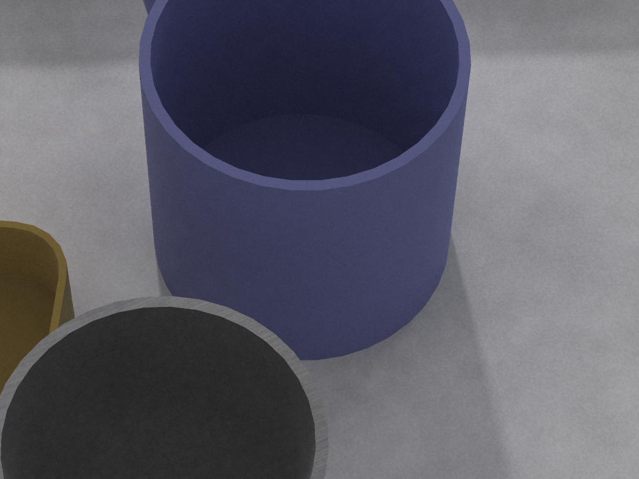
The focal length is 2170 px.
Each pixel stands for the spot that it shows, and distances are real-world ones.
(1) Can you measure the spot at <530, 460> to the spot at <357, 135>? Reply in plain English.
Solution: The straight-line distance between the spot at <530, 460> and the spot at <357, 135> is 11.6 centimetres.
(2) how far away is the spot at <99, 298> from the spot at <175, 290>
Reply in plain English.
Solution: The segment joining the spot at <175, 290> and the spot at <99, 298> has a length of 2.3 centimetres.
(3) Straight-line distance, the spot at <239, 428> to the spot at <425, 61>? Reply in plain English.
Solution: The straight-line distance between the spot at <239, 428> and the spot at <425, 61> is 12.3 centimetres.
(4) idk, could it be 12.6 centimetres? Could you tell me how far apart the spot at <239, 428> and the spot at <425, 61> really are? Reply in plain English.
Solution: In the real scene, the spot at <239, 428> and the spot at <425, 61> are separated by 12.3 centimetres, point to point.
